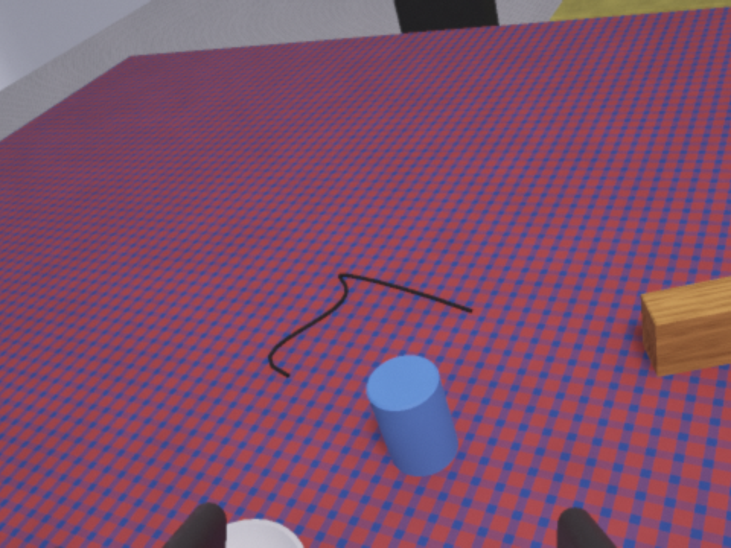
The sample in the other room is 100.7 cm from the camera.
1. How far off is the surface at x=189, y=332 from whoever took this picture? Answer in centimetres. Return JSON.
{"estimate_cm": 65.2}
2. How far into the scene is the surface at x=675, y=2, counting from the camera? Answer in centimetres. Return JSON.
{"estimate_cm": 212.4}
